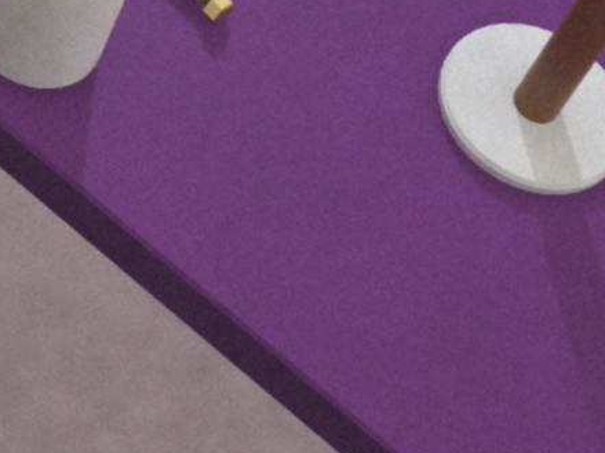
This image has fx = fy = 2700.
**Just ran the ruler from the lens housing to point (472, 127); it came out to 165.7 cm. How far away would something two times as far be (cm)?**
331.4 cm

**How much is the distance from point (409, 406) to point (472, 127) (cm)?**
20.1 cm

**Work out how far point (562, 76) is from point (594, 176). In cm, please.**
7.2 cm

